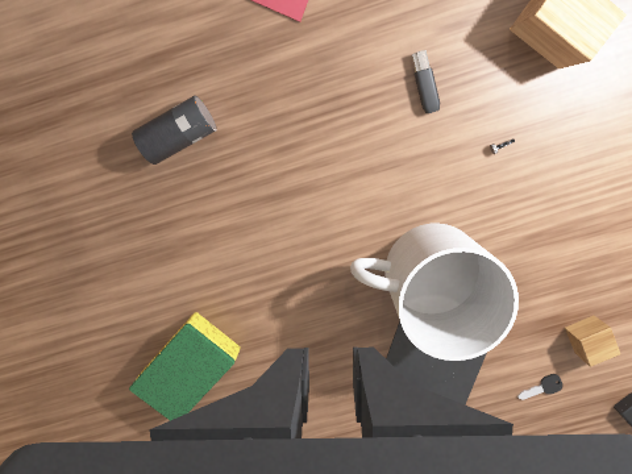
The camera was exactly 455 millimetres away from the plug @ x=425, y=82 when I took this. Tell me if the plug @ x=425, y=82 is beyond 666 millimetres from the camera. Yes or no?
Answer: no
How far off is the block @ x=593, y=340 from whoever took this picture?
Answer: 488 millimetres
